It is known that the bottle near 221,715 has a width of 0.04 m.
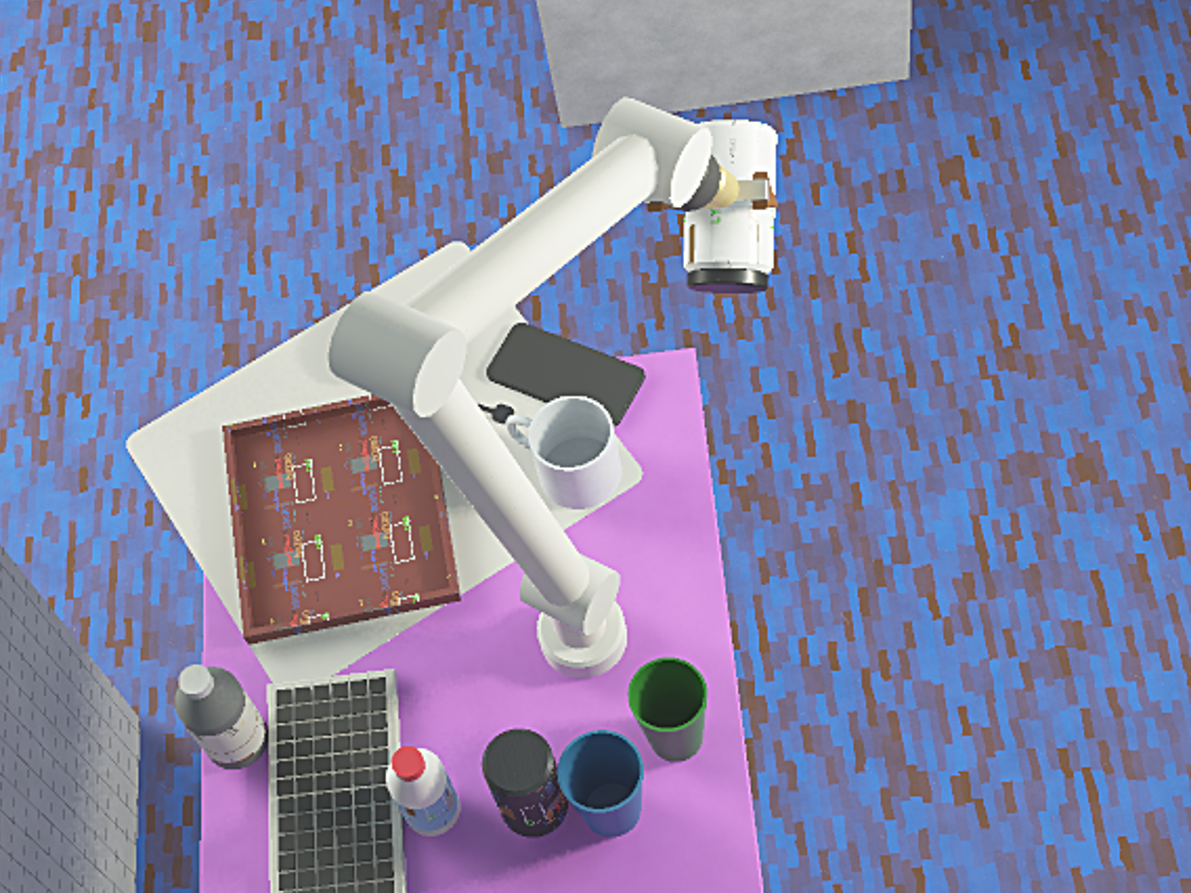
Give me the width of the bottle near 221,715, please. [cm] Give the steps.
Physical size = 4.0 cm, as given
No estimate is needed, so the answer is 4.0 cm.
